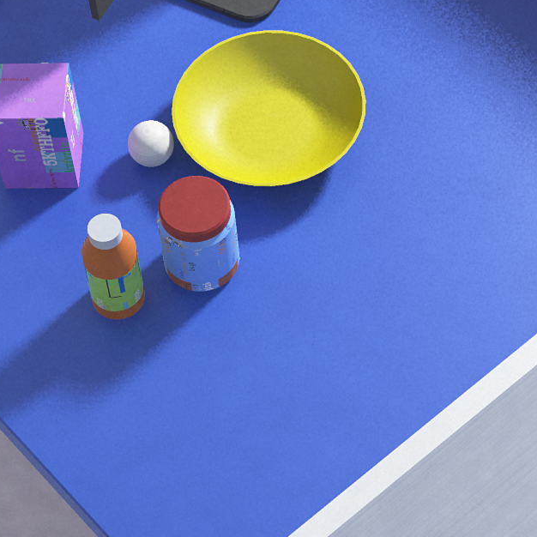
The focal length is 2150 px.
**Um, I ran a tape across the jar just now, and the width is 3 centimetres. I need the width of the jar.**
3 centimetres

